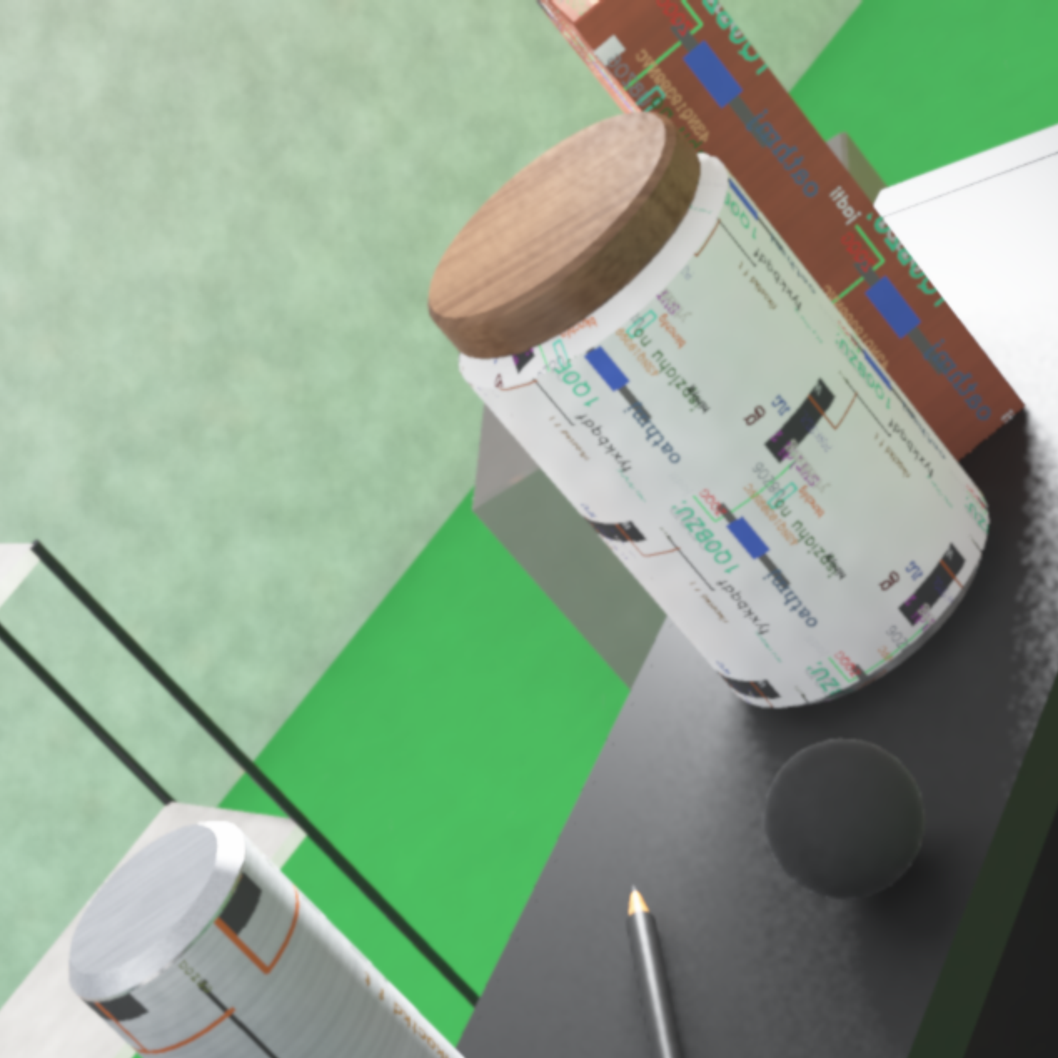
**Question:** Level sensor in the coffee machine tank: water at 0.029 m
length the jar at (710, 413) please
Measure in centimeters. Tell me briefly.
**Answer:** Around 16.6 cm long.

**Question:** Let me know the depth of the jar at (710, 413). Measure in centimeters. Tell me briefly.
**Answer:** Somewhere near 86.8 cm.

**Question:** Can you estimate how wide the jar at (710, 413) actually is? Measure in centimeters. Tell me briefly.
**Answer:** About 8.6 cm across.

